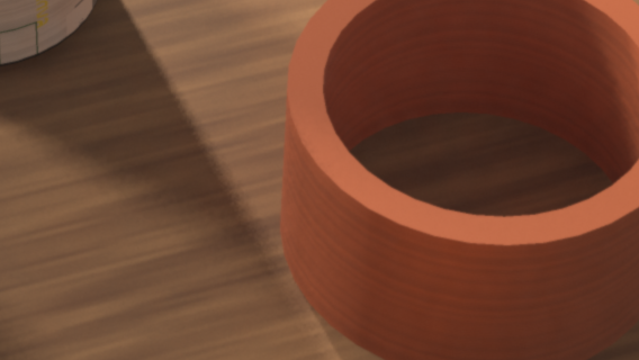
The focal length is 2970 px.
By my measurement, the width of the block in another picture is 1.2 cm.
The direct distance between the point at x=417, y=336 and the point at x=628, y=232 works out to 5.4 cm.
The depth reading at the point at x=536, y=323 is 66.8 cm.
